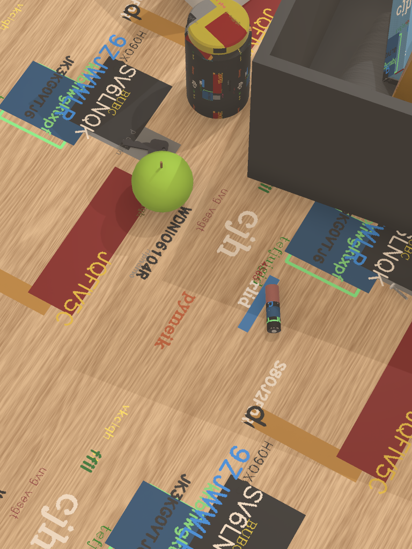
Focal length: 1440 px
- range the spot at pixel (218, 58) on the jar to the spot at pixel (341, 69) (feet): 0.6
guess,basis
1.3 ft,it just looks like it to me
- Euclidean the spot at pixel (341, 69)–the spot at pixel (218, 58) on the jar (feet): 0.6
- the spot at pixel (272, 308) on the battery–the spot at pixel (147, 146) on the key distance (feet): 0.8
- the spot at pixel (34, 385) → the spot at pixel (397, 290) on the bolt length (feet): 1.3
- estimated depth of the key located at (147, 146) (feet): 5.2
